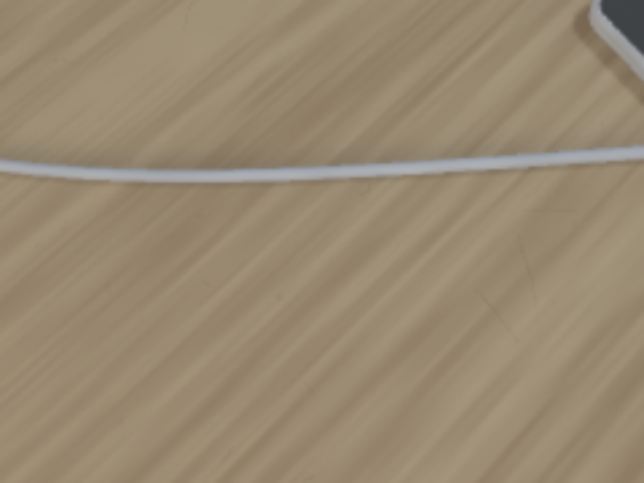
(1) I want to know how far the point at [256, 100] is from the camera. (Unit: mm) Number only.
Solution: 287
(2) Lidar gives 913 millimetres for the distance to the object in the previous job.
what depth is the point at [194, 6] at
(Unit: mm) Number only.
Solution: 305
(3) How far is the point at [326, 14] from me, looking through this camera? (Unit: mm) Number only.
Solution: 298
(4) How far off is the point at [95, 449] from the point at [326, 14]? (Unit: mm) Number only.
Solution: 162
